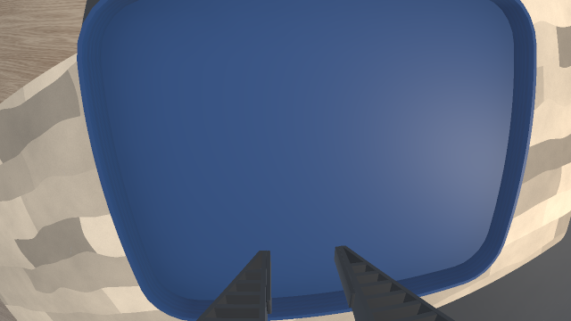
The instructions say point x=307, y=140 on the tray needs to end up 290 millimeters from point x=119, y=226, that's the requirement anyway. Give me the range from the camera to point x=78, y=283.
180 millimeters.
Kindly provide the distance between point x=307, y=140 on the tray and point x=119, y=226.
117 millimeters.
